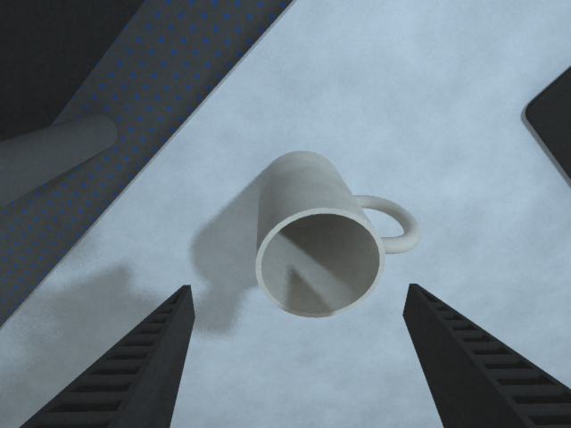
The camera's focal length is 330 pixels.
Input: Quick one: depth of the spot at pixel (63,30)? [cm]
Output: 57 cm
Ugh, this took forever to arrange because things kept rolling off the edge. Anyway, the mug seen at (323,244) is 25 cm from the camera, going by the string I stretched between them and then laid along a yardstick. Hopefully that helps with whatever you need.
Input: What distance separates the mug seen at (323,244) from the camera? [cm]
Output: 25 cm
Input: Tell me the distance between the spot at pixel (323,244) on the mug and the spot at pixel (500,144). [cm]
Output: 17 cm
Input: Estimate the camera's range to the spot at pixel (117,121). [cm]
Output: 84 cm
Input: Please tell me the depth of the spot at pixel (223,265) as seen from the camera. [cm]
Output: 30 cm
